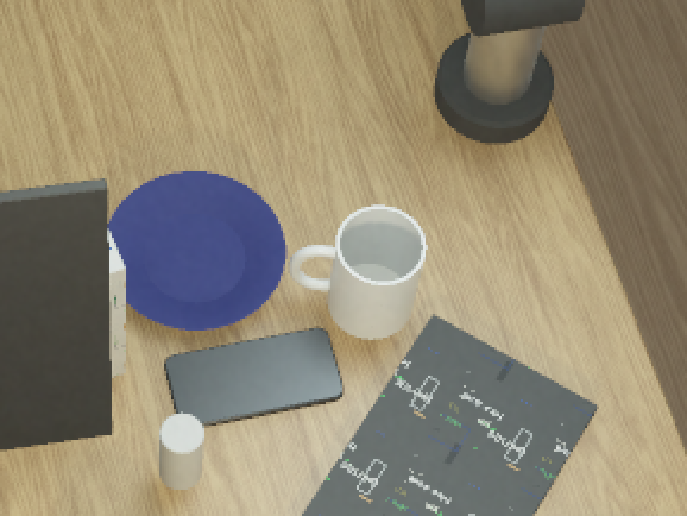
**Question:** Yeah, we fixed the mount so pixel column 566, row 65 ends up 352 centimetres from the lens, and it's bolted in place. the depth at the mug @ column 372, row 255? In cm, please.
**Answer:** 223

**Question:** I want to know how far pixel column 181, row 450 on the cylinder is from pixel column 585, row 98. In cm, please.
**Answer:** 160

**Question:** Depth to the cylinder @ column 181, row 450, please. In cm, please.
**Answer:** 204

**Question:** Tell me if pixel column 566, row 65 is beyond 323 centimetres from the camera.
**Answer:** Yes.

